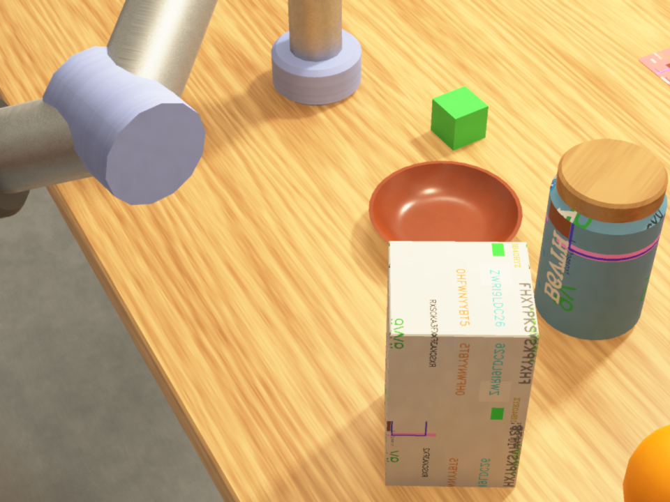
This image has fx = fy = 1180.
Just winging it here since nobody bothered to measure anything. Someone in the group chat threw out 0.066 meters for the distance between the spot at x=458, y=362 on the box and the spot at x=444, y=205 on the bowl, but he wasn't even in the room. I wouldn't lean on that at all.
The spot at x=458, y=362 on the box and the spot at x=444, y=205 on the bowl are 0.266 meters apart.
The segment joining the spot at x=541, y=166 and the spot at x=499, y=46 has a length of 0.163 meters.
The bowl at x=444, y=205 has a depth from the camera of 0.864 meters.
